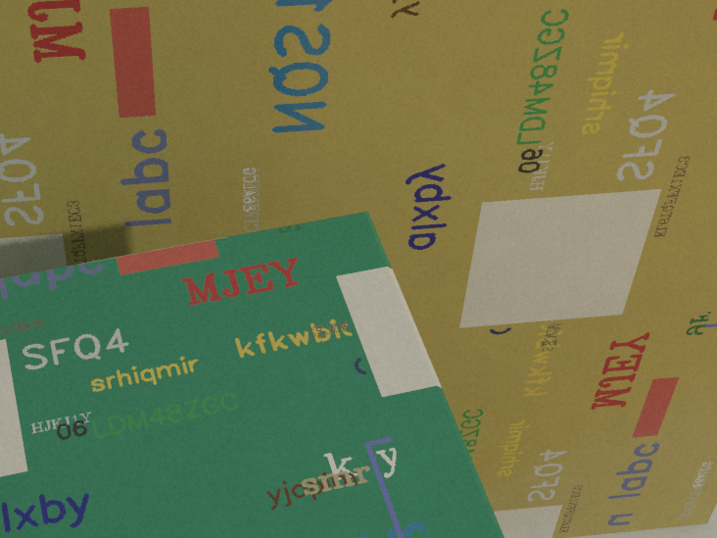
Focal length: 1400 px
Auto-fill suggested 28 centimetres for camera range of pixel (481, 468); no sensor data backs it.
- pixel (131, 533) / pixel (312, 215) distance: 10 centimetres.
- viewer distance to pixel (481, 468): 33 centimetres.
